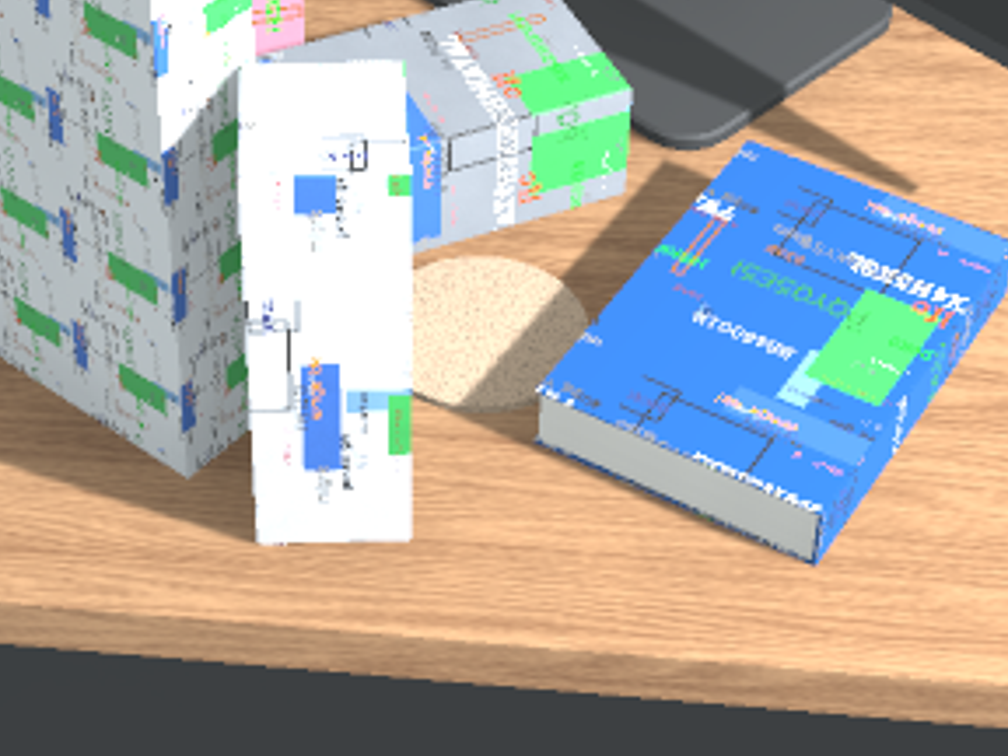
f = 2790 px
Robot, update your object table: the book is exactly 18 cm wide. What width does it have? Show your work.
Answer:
Actual size = 18.0 cm, as given
No estimate is needed, so the answer is 18.0 cm.
